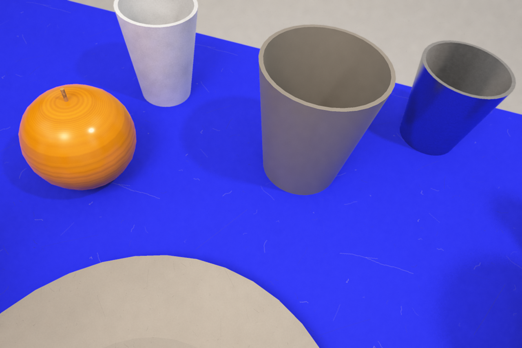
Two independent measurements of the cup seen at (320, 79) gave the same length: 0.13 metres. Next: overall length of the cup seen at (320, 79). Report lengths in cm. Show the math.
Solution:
Physical size ~ 13.0 cm (from the question)
There's nothing to calculate: the length is 13.0 cm.
